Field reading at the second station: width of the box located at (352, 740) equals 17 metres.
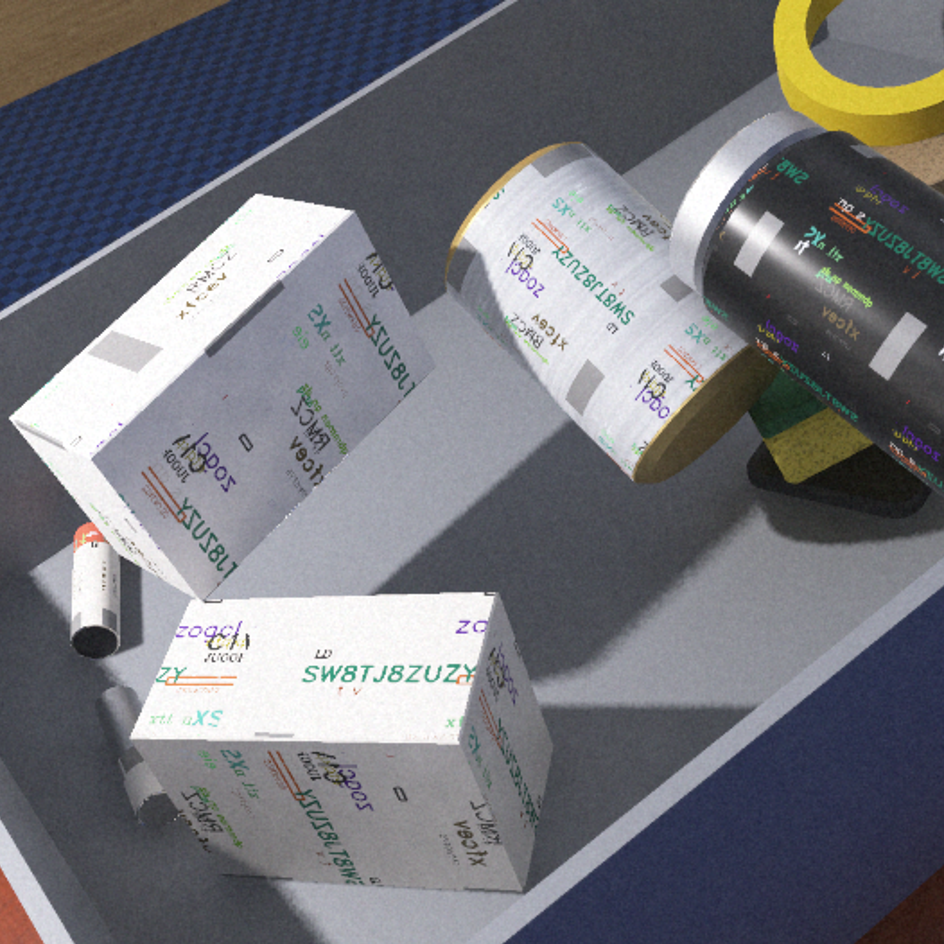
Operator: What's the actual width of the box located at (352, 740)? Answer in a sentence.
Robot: That 17 metres doesn't fit this picture. I'd estimate 0.1 metres.
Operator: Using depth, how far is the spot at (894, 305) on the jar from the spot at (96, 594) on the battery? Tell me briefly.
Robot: Around 0.35 metres, point to point.
